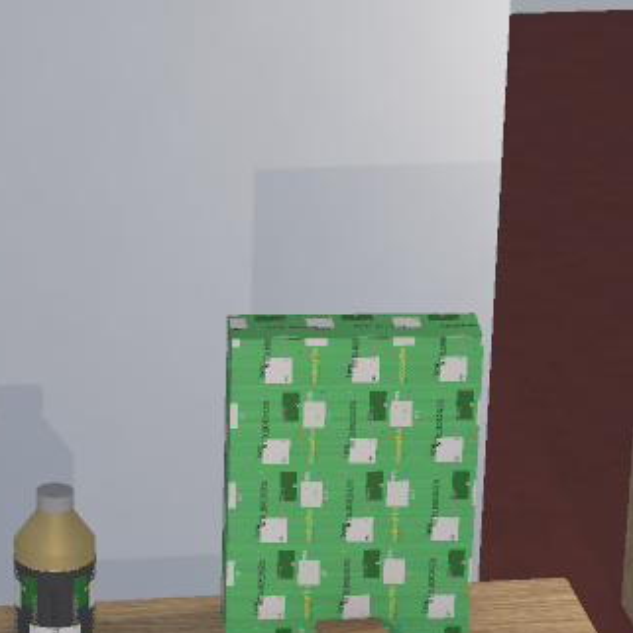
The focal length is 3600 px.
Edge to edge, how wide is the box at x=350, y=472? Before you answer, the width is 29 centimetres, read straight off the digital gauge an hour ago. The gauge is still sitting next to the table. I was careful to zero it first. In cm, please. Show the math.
Real size ≈ 29.0 cm (from the question)
There's nothing to calculate: the width is 29.0 cm.
